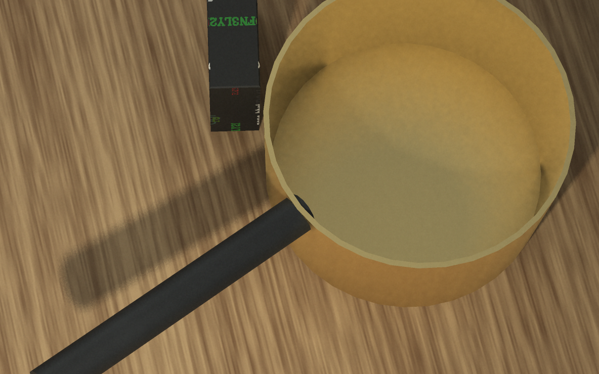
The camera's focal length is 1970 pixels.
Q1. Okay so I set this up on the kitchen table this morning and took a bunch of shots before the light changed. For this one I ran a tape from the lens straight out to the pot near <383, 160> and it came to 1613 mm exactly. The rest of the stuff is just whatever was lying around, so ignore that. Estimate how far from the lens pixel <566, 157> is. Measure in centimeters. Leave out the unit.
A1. 148.5

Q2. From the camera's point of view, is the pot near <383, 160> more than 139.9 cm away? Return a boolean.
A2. True

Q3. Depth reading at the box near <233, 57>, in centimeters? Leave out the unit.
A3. 153.1

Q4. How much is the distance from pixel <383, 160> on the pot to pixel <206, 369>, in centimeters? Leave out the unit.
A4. 22.4

